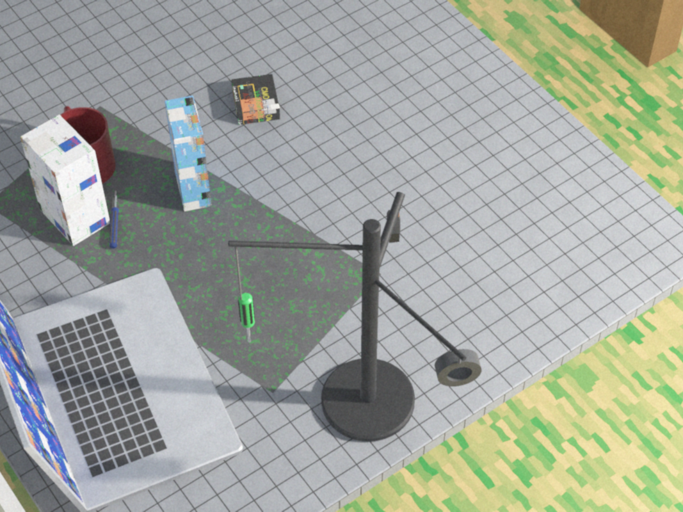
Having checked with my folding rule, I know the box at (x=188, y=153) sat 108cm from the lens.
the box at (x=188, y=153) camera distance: 108cm.
